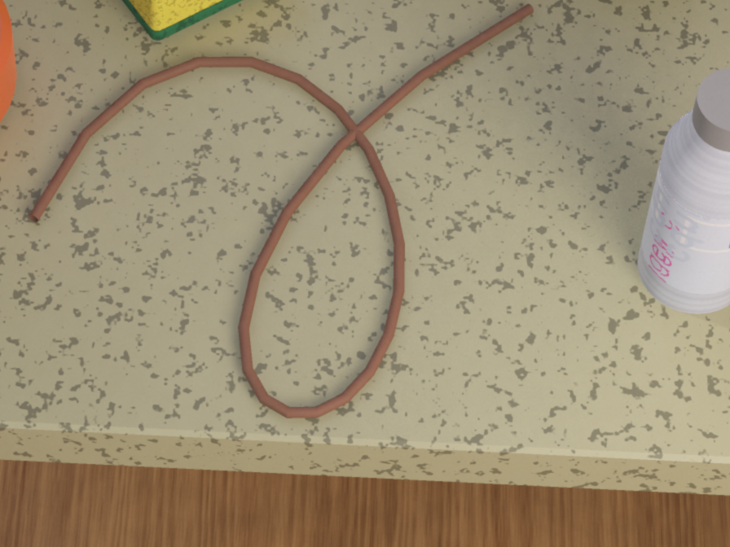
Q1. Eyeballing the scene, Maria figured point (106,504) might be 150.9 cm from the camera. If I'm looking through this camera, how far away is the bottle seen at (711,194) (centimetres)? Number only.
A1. 102.7

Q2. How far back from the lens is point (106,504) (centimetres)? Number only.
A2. 186.1

